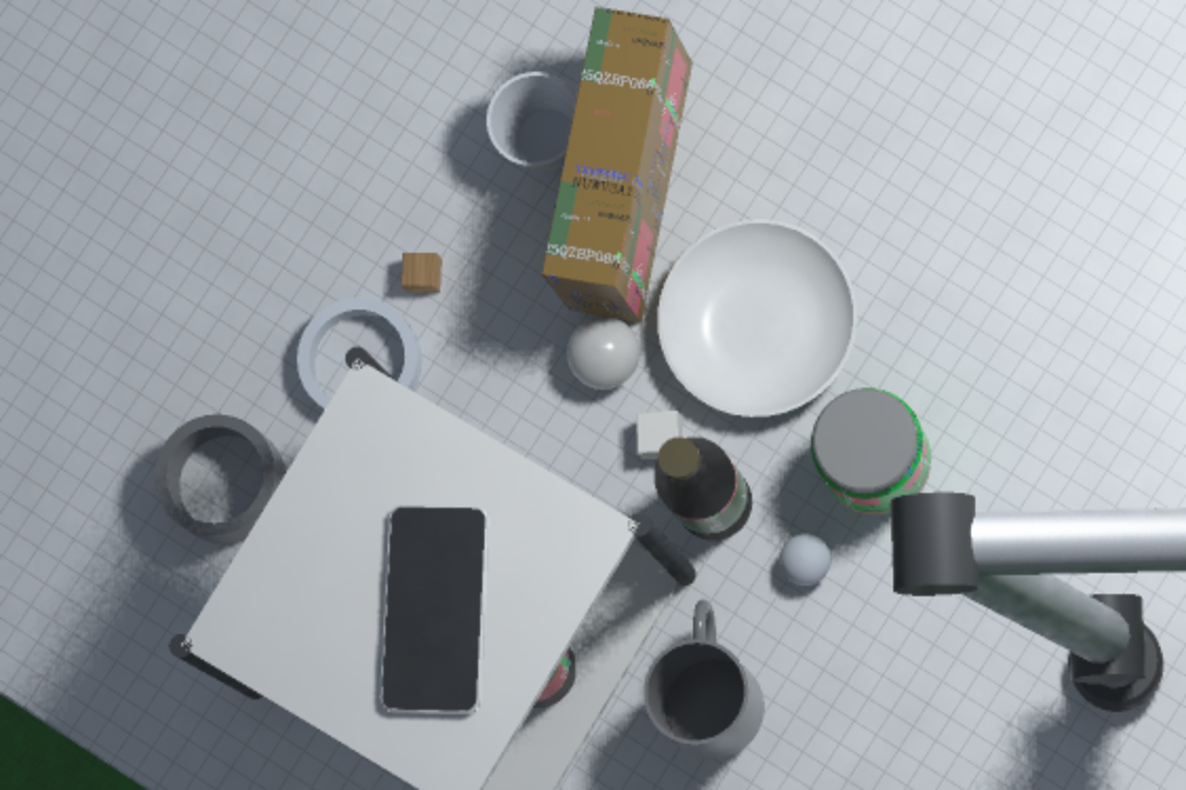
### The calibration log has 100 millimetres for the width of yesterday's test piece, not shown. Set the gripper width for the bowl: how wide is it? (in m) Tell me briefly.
Something like 0.15 m.

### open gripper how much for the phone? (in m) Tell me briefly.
Close to 0.07 m.

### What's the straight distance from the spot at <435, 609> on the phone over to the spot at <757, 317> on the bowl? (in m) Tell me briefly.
Somewhere around 0.44 m.

